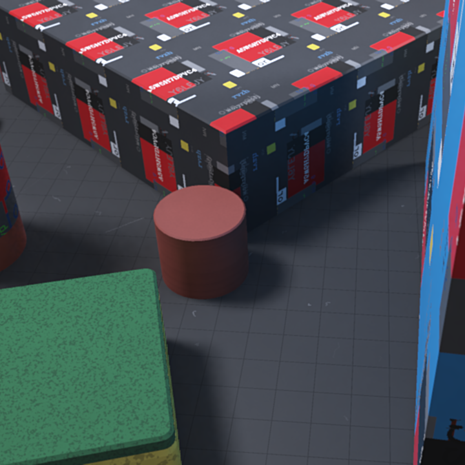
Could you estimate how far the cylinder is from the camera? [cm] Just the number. 28.1
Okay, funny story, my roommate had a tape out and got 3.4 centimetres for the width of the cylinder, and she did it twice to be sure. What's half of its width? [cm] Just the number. 1.7
